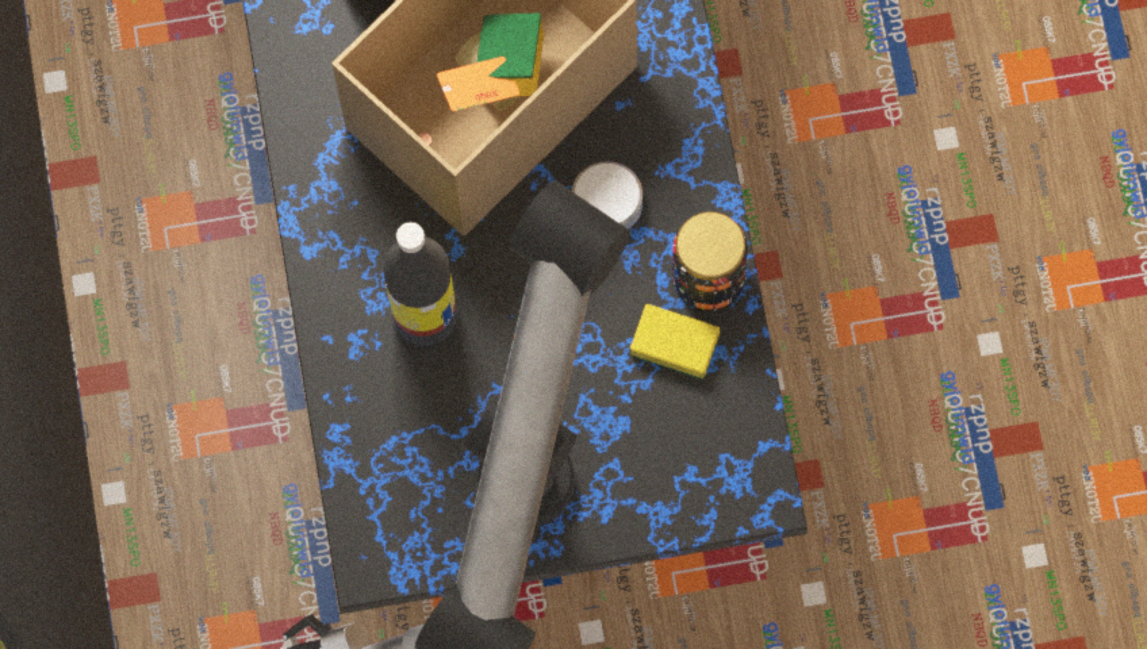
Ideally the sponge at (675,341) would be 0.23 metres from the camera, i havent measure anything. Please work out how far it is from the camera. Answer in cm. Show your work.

Actual size ≈ 6.5 cm
Edges: (666, 366), (683, 315)
Size in pixels = sqrt((683 - 666)^2 + (366 - 315)^2) = 54 px
Focal length ≈ 4000 px
Depth = focal length * actual size / size in pixels = 4000 * 6.5 / 54 = 481.5 cm
